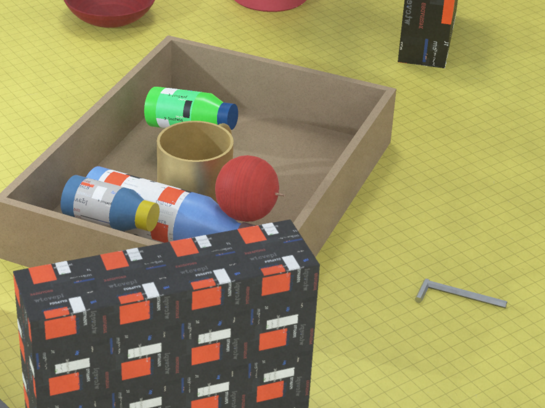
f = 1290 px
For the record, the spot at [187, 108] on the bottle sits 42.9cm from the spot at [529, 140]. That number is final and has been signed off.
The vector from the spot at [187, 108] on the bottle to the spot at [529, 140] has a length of 42.9cm.
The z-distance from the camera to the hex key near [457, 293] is 132.7cm.
